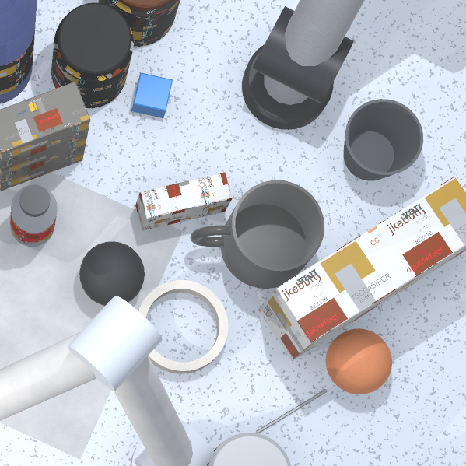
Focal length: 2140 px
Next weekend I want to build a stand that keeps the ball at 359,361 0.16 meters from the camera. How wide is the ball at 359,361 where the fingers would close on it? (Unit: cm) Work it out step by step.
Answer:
Distance ≈ 215.7 cm
Opposite edges: (335, 338), (382, 384)
Span in the image = √((382 − 335)² + (384 − 338)²) = 66 px
Actual span = distance × span in the image ÷ focal length = 215.7 × 66 ÷ 2140 = 6.7 cm
